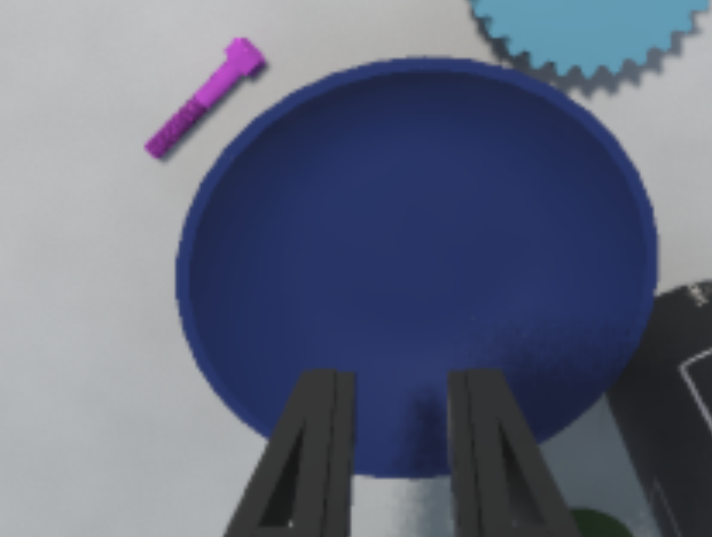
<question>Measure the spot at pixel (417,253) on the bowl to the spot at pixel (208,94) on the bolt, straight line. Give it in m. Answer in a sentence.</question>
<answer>The direct distance between the spot at pixel (417,253) on the bowl and the spot at pixel (208,94) on the bolt works out to 0.064 metres.</answer>
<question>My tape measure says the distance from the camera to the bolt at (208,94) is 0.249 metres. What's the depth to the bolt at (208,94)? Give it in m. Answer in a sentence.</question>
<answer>The bolt at (208,94) has a depth from the camera of 0.249 metres.</answer>
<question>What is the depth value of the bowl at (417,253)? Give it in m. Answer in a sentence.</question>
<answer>Relative to the camera, the bowl at (417,253) sits at a depth of 0.273 metres.</answer>
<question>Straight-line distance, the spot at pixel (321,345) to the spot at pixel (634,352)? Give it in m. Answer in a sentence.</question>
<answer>Measured point to point, the spot at pixel (321,345) and the spot at pixel (634,352) are 0.077 metres apart.</answer>
